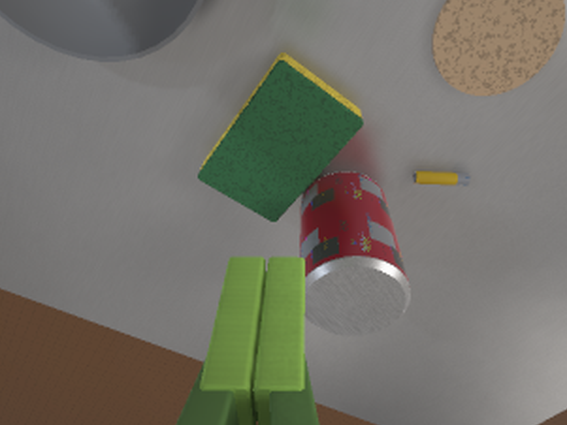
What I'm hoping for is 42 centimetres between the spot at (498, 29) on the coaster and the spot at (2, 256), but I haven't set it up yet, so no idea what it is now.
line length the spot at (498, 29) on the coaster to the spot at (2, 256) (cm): 47
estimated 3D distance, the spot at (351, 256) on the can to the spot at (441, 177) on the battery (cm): 13
